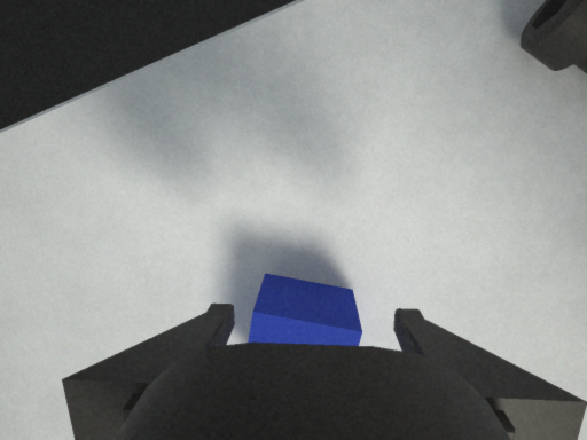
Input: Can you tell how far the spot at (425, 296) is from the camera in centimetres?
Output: Around 18.9 centimetres
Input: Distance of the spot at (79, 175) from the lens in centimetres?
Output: Around 18.1 centimetres
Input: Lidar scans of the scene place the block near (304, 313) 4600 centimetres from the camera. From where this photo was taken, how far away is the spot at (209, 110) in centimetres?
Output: Around 16.8 centimetres
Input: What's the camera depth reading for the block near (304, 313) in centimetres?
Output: 4600 centimetres can't be right. It looks like about 15.9 centimetres.
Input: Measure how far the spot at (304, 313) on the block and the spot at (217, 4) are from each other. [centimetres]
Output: Around 78.9 centimetres
